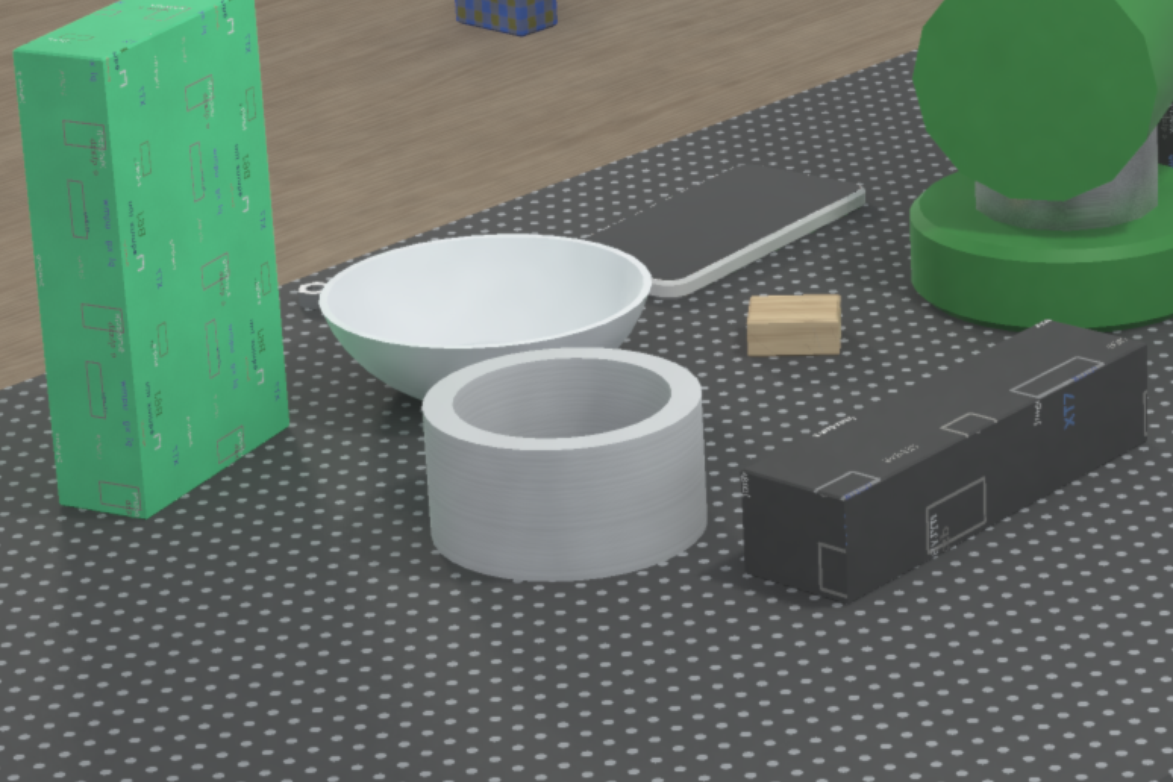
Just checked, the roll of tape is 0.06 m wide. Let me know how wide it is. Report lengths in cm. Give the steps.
Physical span: about 6.0 cm (your figure)
Answer: 6.0 cm
